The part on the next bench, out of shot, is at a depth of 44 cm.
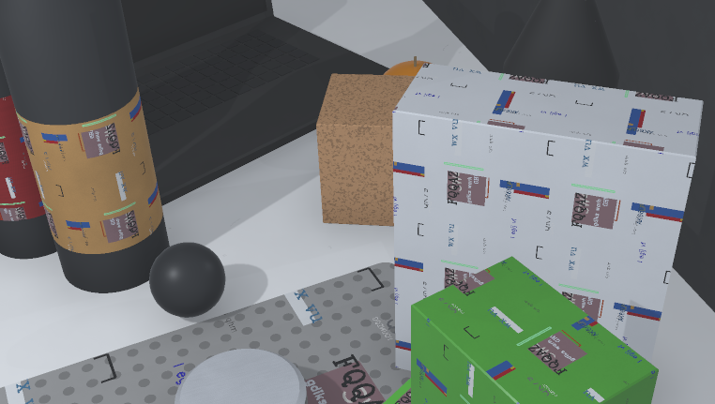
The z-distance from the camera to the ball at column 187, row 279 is 66 cm.
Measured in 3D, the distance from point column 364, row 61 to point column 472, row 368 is 62 cm.
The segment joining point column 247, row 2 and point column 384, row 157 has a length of 42.2 cm.
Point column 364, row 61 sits 100.4 cm from the camera.
